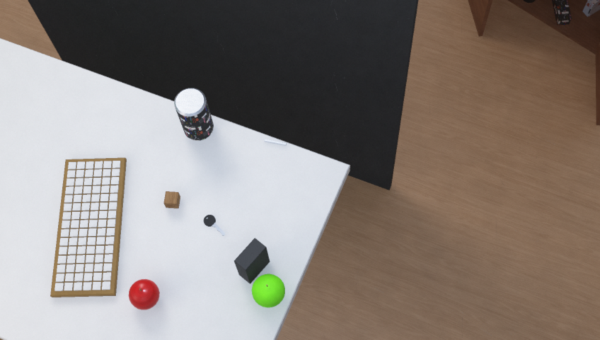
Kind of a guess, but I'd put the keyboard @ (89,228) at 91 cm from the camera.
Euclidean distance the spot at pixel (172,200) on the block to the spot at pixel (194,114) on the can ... 18 cm
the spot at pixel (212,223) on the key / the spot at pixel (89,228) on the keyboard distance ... 25 cm
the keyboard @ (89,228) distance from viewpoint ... 172 cm
